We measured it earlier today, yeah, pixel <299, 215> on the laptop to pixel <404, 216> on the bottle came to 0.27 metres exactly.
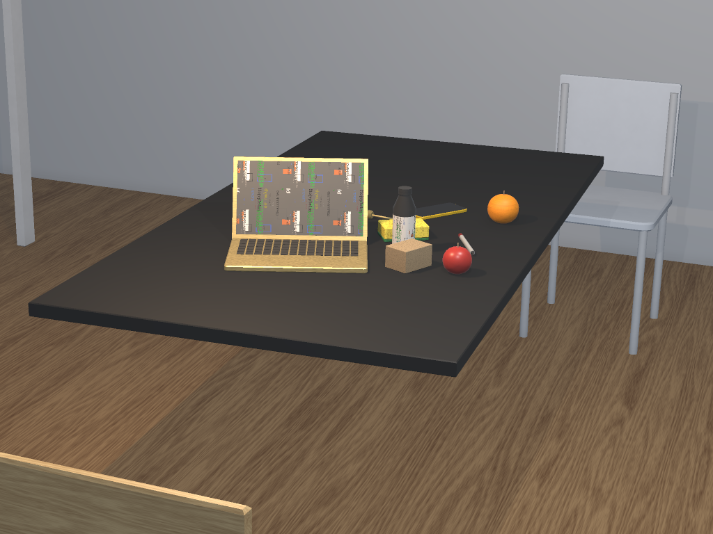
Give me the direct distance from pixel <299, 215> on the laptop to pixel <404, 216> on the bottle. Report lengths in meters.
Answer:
0.27 m
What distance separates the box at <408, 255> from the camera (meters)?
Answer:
around 3.13 m
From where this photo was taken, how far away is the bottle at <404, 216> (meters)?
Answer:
around 3.24 m
